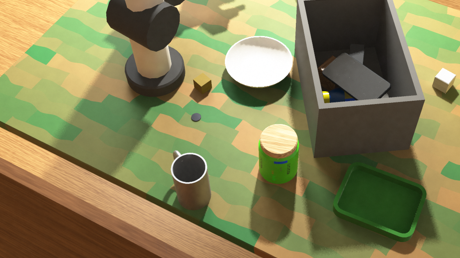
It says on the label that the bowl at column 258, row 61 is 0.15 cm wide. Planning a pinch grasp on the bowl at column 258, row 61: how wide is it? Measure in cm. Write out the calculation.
0.15 cm can't be right, so I'll go by the picture.
Distance ≈ 141.9 cm
Endpoints: (225, 62), (292, 62)
Size in pixels = 292 - 225 = 67 px
Focal length ≈ 630 px
Real size = distance * size in pixels / focal length = 141.9 * 67 / 630 = 15.1 cm
